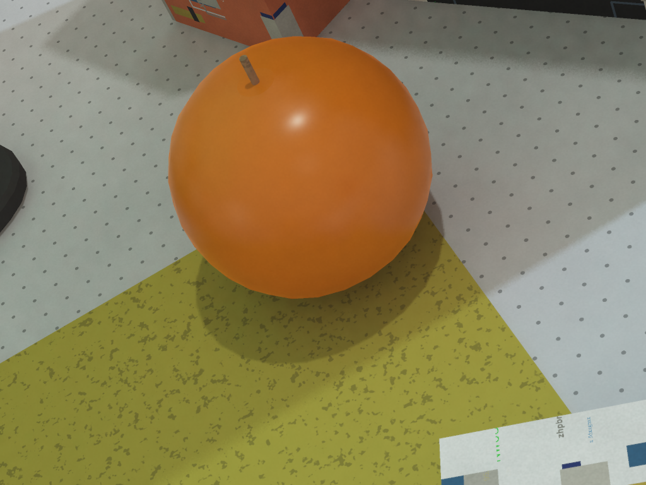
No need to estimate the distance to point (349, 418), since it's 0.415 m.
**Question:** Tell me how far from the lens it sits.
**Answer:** 0.415 m.

